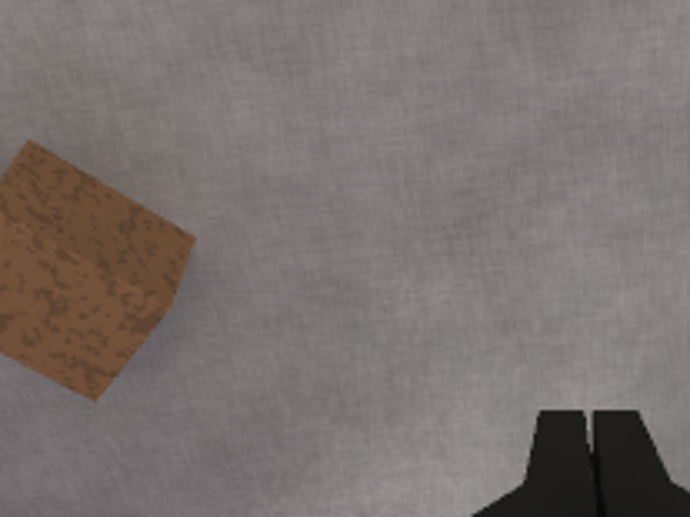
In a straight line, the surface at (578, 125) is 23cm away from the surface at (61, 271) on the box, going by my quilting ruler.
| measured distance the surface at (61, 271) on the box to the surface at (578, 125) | 23cm. |
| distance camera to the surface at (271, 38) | 46.2cm. |
